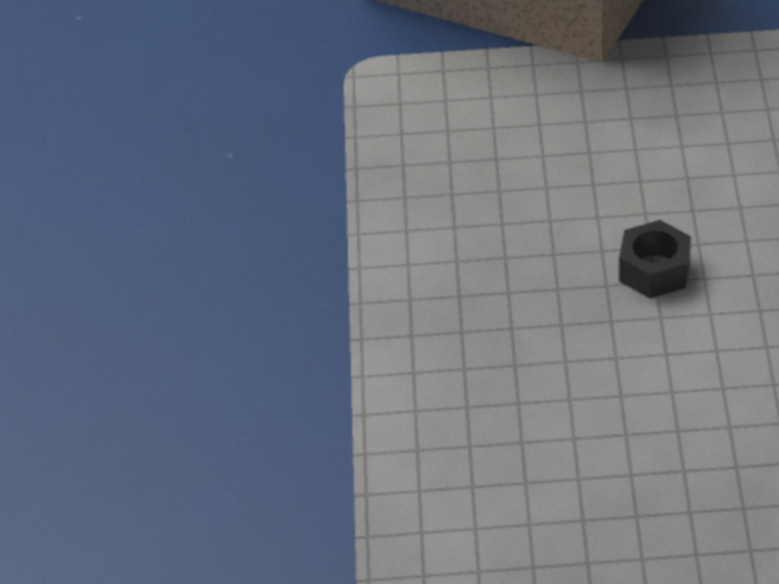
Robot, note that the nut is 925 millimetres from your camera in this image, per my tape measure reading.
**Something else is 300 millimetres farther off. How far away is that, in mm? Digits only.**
1225

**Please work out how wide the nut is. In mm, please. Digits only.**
27

